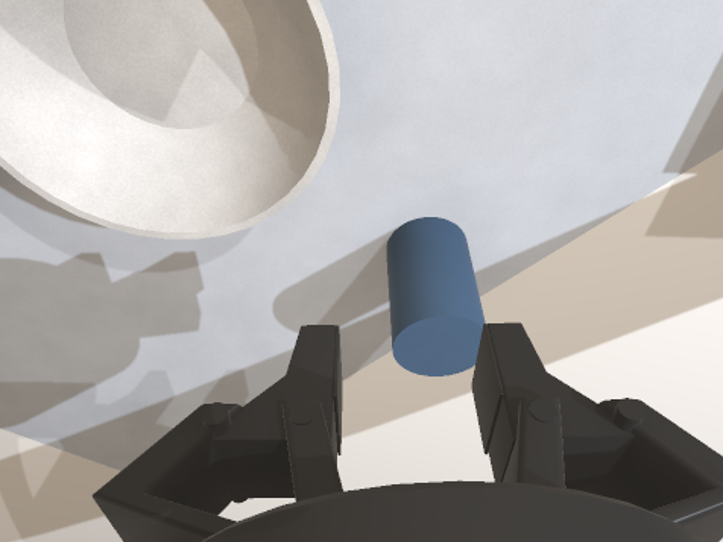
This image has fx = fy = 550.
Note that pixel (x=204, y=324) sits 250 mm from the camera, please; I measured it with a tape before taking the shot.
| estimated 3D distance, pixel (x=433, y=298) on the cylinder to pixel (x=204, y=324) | 120 mm |
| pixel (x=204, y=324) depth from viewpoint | 250 mm |
